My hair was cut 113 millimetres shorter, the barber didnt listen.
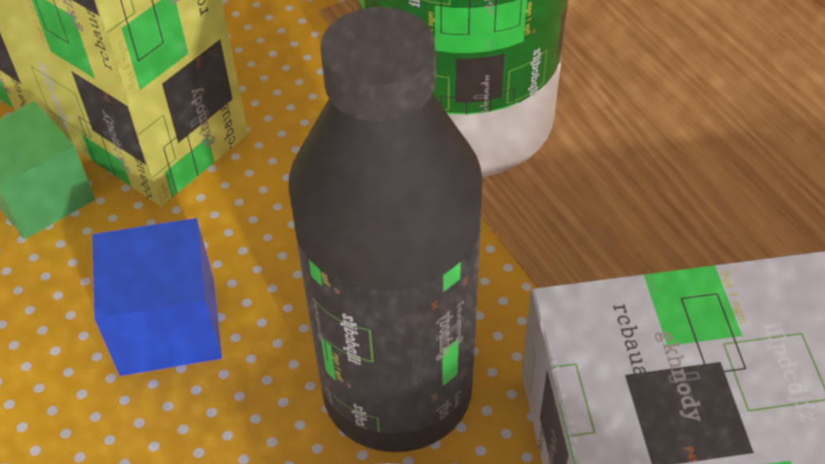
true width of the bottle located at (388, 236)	55 millimetres
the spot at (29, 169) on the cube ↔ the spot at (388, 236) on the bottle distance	206 millimetres
